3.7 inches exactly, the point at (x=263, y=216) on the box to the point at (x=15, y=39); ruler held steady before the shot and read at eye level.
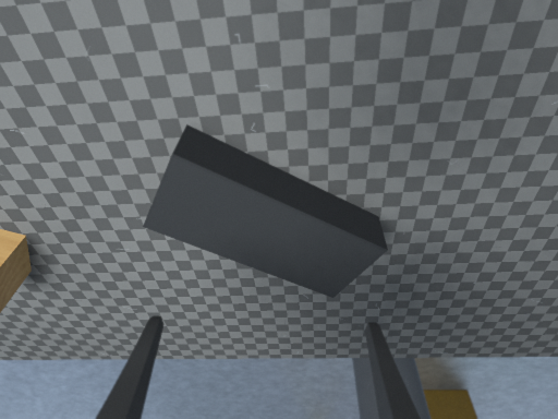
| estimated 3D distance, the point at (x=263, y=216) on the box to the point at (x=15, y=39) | 3.7 inches |
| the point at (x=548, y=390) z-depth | 71.9 inches |
